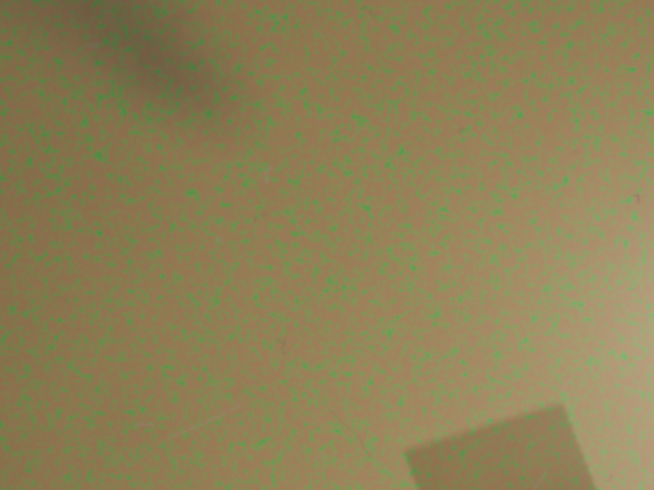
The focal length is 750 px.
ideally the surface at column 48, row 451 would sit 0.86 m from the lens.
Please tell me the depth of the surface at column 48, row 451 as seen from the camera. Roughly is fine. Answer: About 0.32 m.
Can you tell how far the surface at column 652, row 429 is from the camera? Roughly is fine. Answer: The depth is 0.3 m.
